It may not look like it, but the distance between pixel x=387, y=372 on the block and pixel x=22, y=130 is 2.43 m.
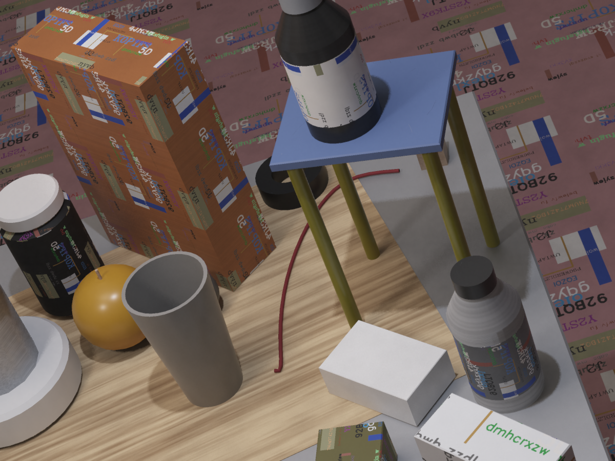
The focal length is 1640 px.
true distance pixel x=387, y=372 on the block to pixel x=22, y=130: 2.43 m
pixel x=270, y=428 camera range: 1.66 m
